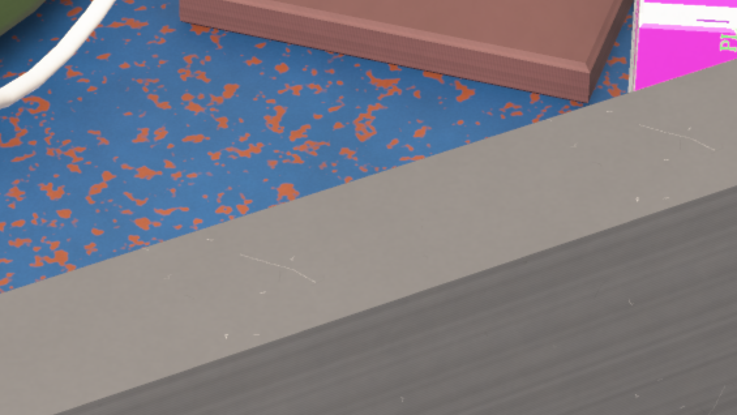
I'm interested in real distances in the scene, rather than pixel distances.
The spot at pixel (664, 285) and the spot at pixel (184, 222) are 60.1 cm apart.
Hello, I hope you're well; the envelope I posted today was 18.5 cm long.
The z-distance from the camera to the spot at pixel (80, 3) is 106.6 cm.
